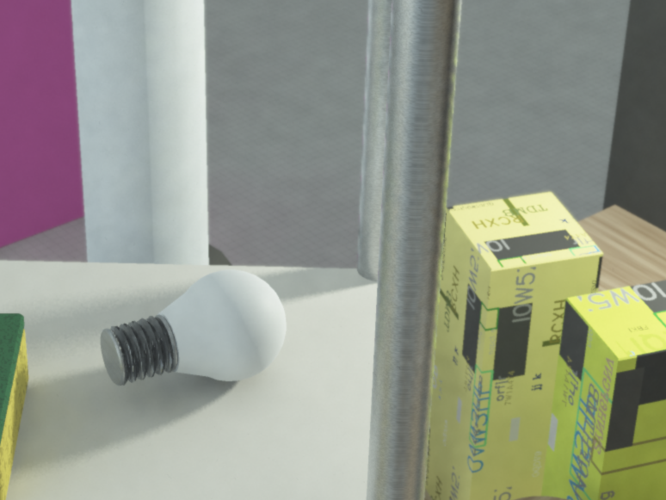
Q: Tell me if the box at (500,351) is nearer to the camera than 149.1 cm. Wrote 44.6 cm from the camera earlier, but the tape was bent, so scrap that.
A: yes
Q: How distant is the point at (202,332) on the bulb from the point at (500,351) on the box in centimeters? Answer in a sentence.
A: They're about 28.2 cm apart.
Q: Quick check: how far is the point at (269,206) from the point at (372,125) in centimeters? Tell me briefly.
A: Roughly 211.8 cm in a straight line.
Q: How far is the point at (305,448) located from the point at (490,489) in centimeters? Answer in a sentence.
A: It comes to 32.4 cm.
